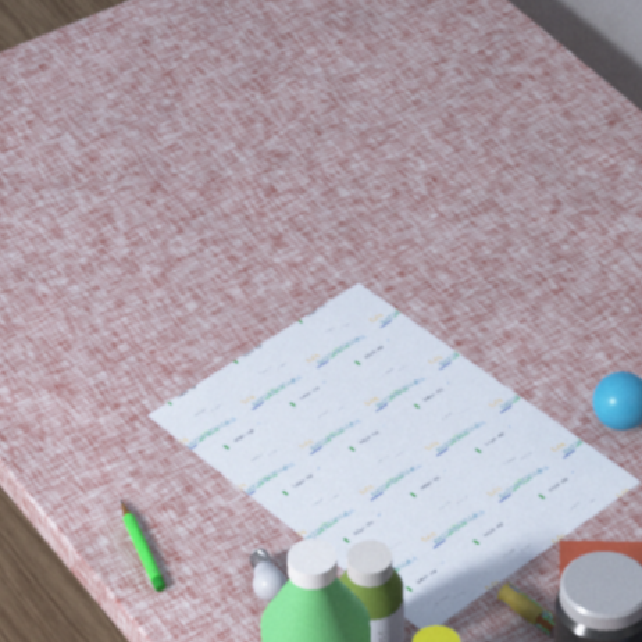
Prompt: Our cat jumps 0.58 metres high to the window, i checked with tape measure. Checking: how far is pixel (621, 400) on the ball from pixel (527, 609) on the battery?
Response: 0.19 metres.

